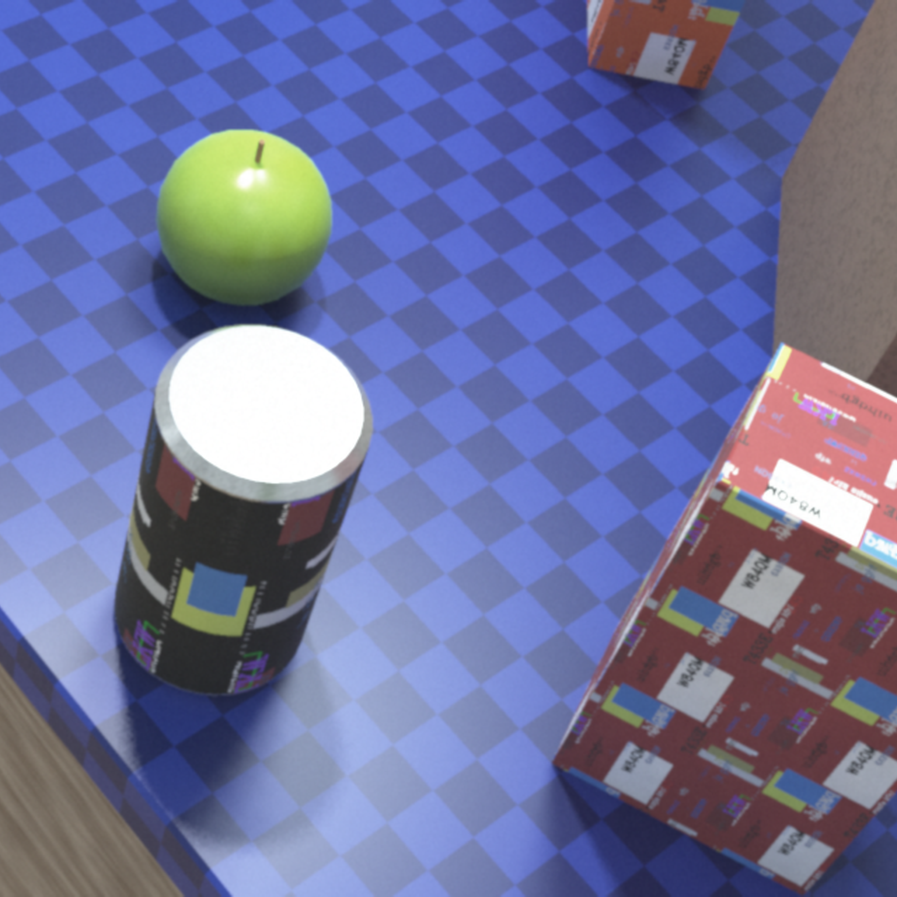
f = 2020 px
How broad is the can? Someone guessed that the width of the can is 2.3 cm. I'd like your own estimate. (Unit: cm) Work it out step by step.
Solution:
Depth ≈ 62.0 cm
Edges: (138, 477), (336, 543)
Size in pixels = √((336 − 138)² + (543 − 477)²) = 209 px
Real size = depth × size in pixels / focal length = 62.0 × 209 / 2020 = 6.4 cm
